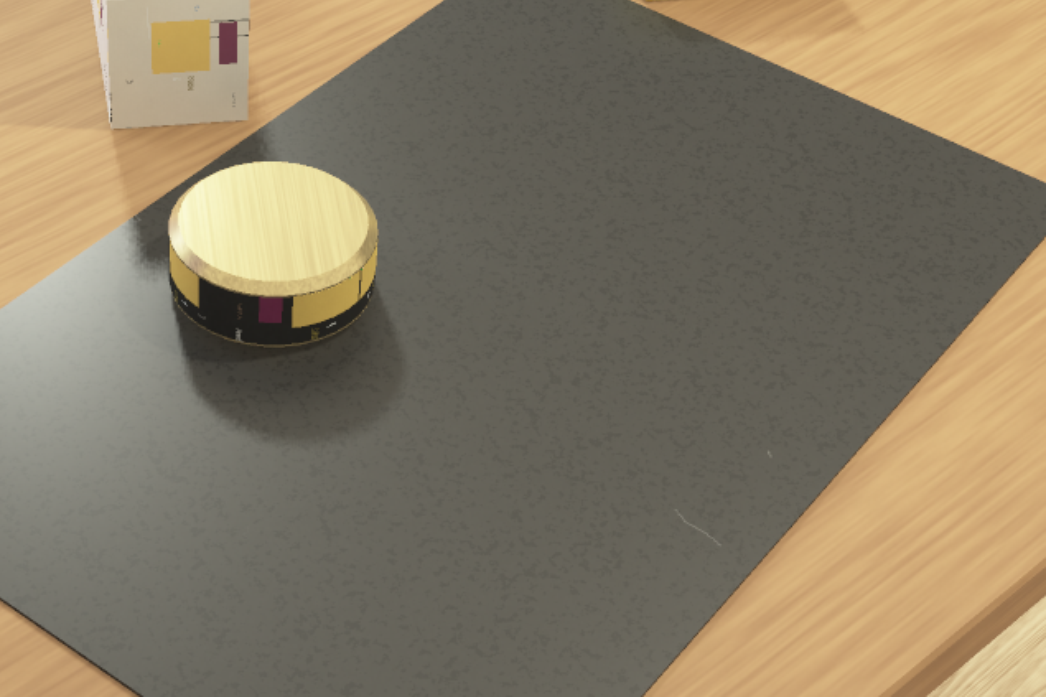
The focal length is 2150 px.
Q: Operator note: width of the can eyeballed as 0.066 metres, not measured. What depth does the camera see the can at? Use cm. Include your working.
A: True size ≈ 8.3 cm
Endpoints: (168, 254), (376, 254)
Apparent size = 376 - 168 = 208 px
Distance = focal length * true size / apparent size = 2150 * 8.3 / 208 = 85.8 cm
